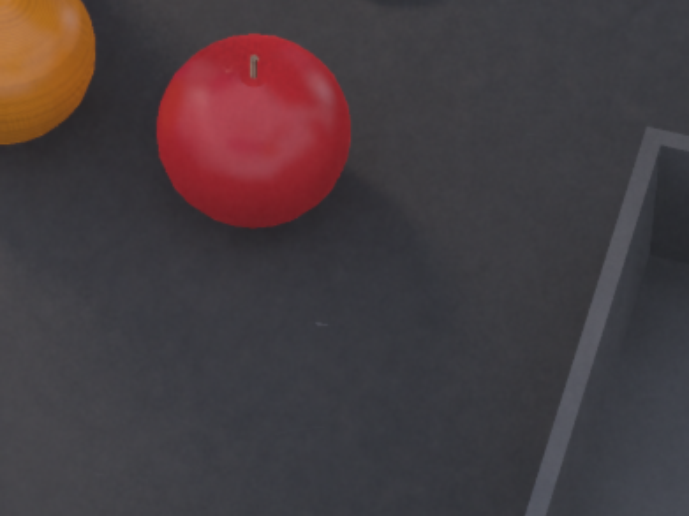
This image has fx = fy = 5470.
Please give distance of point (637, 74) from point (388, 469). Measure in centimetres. 20cm
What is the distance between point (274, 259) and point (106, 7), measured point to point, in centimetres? 13cm
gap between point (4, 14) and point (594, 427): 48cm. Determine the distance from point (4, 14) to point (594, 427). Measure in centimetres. 48cm
